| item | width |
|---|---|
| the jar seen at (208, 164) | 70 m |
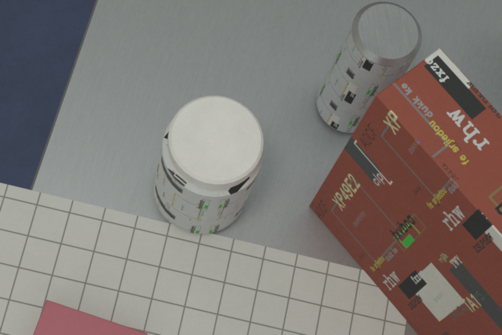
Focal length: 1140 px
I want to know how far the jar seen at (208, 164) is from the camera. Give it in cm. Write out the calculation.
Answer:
70 m can't be right, so I'll go by the picture.
True span ≈ 7.0 cm
Opposite edges: (161, 150), (255, 179)
Span in the image = √((255 - 161)² + (179 - 150)²) = 98 px
Depth = focal length × true span / span in the image = 1140 × 7.0 / 98 = 81.4 cm
